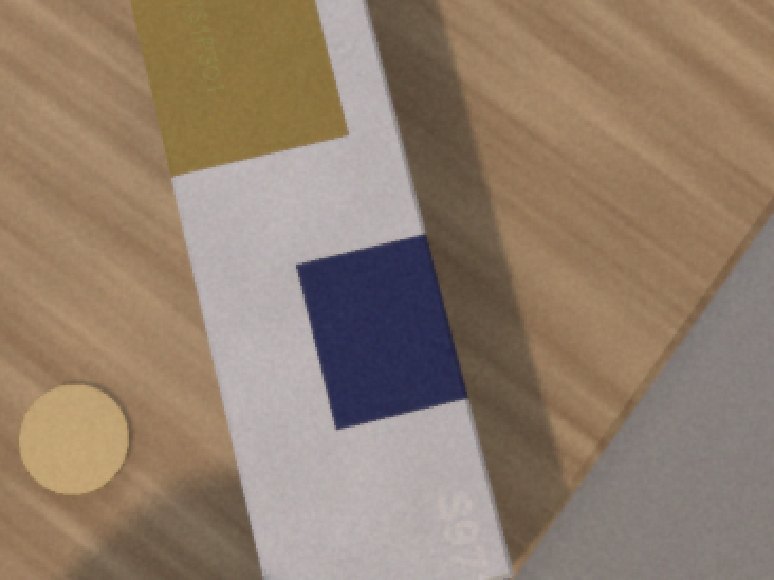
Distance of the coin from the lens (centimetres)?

45.6 cm.

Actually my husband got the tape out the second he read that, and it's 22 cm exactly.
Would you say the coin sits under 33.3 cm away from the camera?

Yes.

